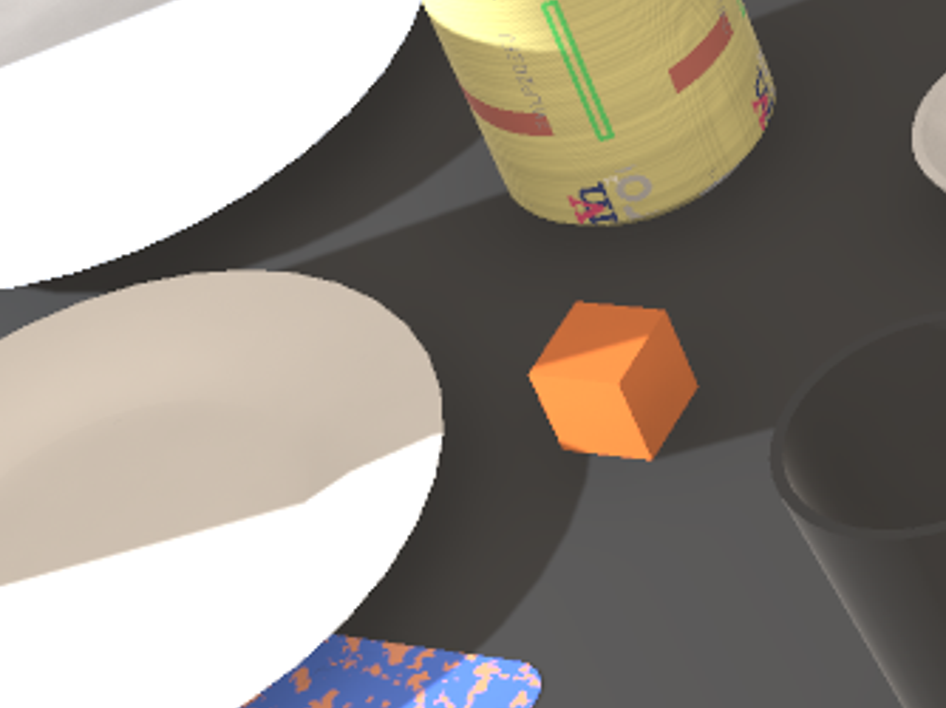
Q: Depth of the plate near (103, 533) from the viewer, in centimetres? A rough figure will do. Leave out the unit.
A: 110
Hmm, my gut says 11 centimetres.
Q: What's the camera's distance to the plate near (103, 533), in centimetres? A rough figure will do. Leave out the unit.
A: 110
